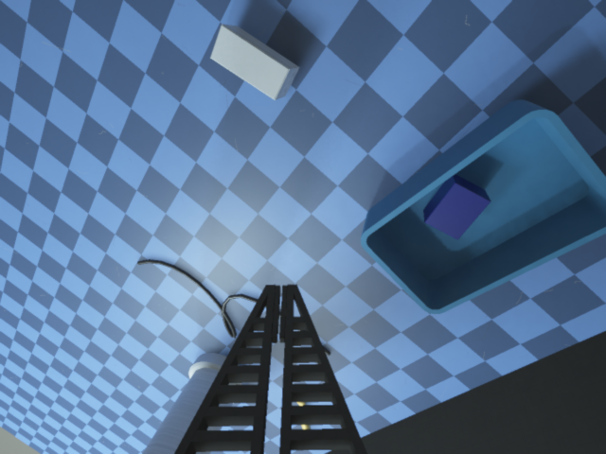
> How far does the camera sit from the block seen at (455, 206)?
About 27.2 cm.
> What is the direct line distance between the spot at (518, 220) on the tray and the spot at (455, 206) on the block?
About 6.6 cm.
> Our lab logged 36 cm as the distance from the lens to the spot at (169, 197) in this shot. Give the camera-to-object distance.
36 cm.
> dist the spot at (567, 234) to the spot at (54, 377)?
About 81.2 cm.
